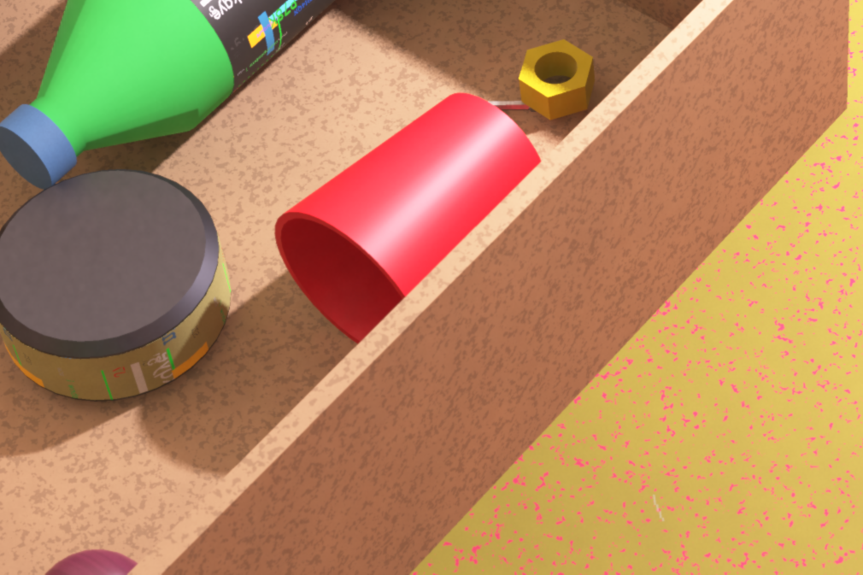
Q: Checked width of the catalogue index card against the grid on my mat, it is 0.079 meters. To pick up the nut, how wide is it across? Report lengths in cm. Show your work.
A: Distance from the camera ≈ 102.0 cm
Endpoints: (520, 84), (594, 74)
Apparent size = √((594 - 520)² + (84 - 74)²) = 75 px
Focal length ≈ 2700 px
Real size = distance from the camera · apparent size / focal length = 102.0 · 75 / 2700 = 2.8 cm
